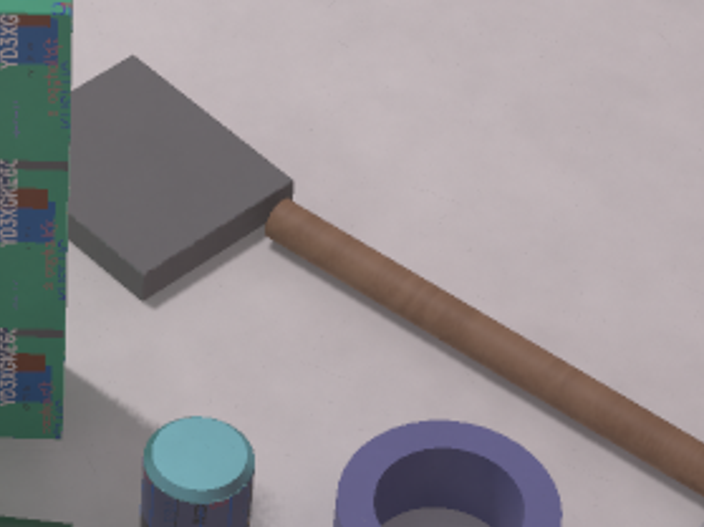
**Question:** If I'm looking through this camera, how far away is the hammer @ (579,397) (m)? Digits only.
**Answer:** 1.76

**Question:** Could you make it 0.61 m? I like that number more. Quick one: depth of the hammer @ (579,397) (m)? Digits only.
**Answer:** 1.76

